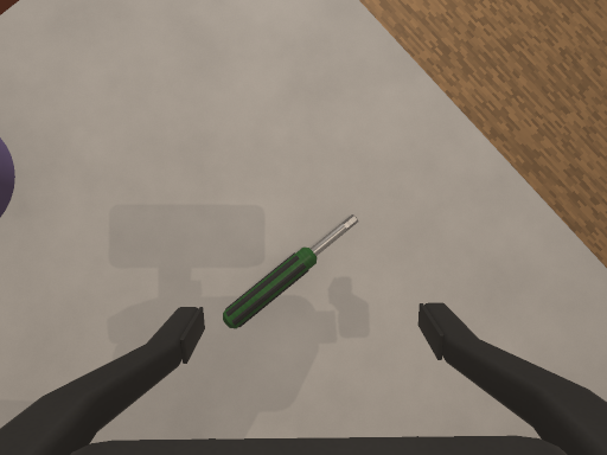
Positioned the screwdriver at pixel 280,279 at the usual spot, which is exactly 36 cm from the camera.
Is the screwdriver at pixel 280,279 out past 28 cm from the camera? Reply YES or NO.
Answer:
YES.
